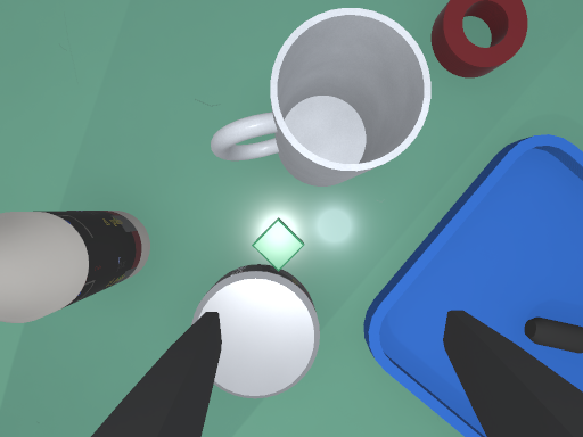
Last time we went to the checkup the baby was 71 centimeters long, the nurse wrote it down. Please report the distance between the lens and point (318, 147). Depth: 24.4 centimeters.
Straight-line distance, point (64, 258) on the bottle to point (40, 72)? Straight line: 17.1 centimeters.
